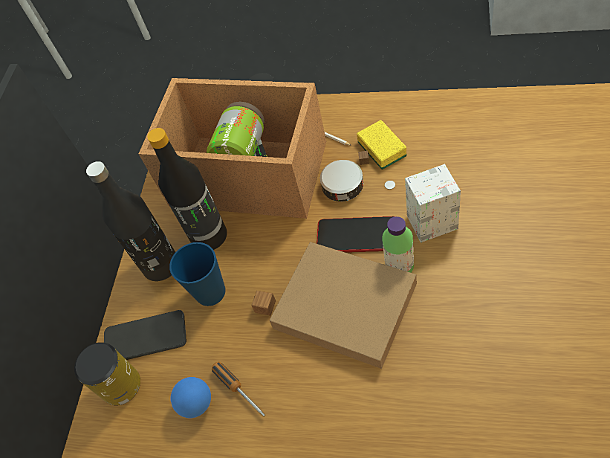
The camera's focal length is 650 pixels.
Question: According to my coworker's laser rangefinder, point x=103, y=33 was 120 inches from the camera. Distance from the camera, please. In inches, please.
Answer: 120 inches

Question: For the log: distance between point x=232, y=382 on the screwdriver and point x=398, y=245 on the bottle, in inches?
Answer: 14.8 inches

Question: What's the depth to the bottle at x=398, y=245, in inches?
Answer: 44.5 inches

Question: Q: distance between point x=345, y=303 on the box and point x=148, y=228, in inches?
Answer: 15 inches

